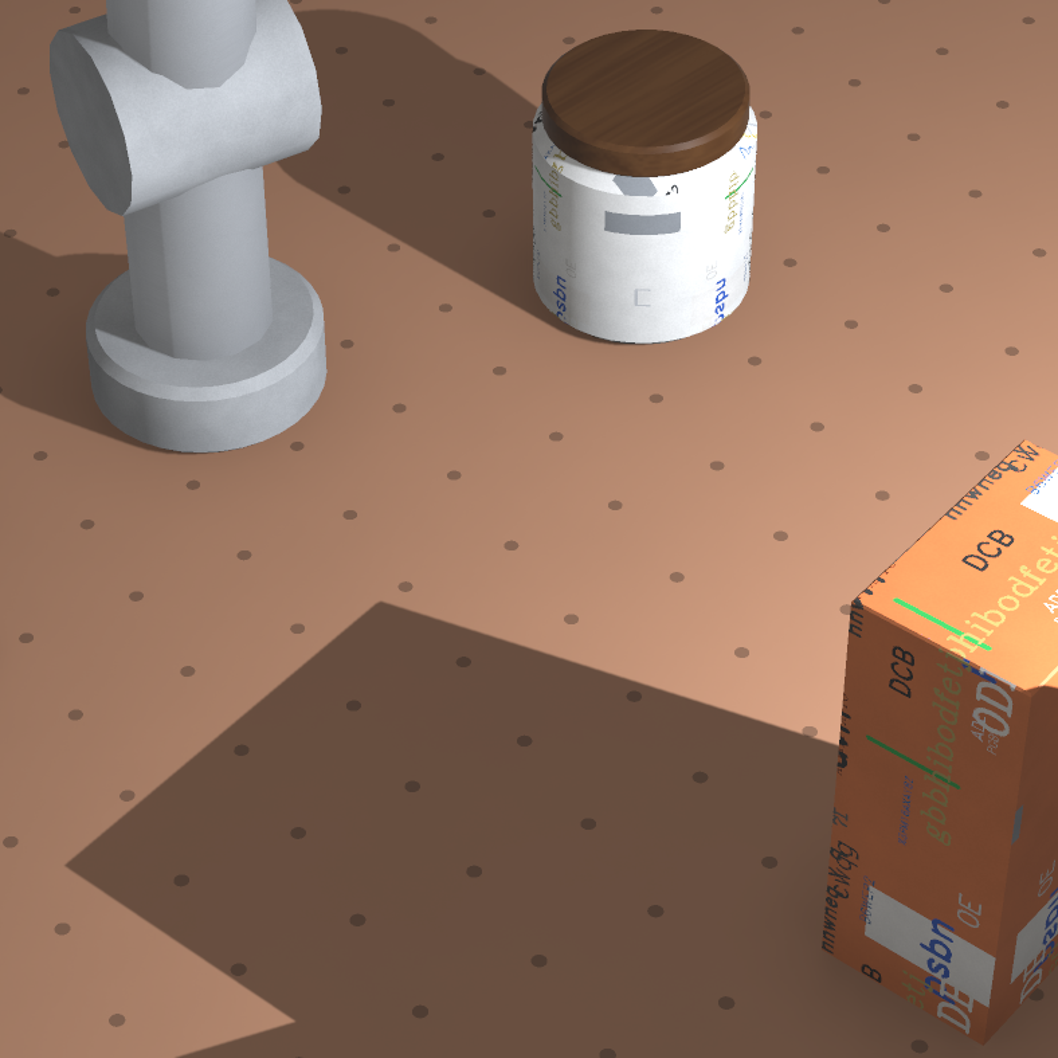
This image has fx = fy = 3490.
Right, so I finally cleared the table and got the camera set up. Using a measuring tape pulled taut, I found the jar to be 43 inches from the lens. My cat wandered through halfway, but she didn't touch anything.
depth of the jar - 43 inches
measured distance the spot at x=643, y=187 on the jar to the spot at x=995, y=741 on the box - 12 inches
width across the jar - 3 inches
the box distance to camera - 34 inches
